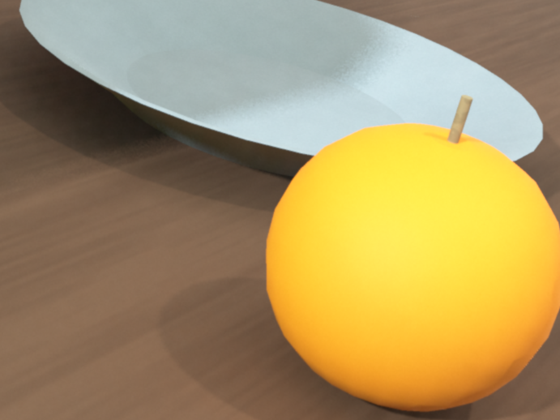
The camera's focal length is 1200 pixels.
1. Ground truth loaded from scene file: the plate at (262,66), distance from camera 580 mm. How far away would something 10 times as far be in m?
5.8 meters
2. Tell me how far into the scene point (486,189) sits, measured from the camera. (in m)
about 0.305 meters
